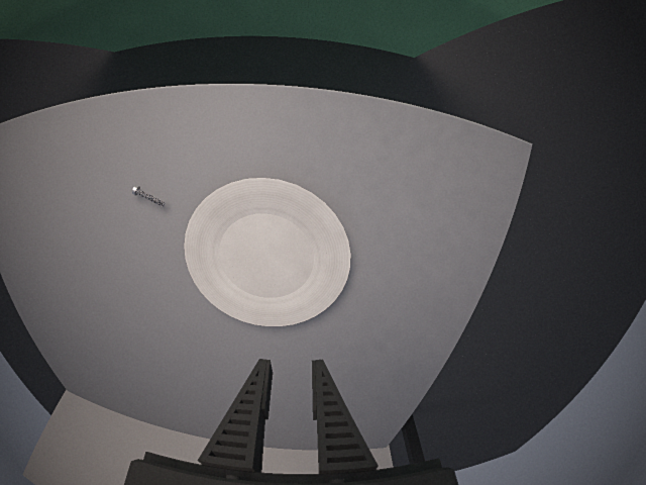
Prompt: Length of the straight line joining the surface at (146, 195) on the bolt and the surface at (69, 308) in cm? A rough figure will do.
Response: 43 cm

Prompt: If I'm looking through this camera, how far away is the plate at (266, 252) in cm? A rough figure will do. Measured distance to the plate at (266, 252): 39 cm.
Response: 39 cm

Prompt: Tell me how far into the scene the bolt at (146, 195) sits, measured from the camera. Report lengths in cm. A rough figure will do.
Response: 34 cm

